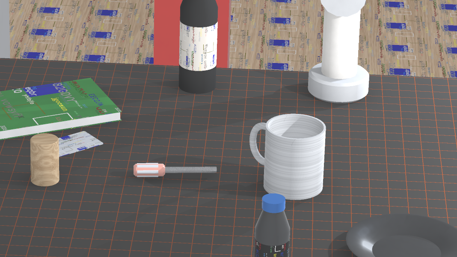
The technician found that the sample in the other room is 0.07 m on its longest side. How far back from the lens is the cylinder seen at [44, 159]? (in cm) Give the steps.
Real size ≈ 7.6 cm
Edges: (44, 133), (44, 186)
Size in pixels = 186 - 133 = 53 px
Focal length ≈ 1950 px
Depth = focal length · real size / size in pixels = 1950 · 7.6 / 53 = 279.6 cm
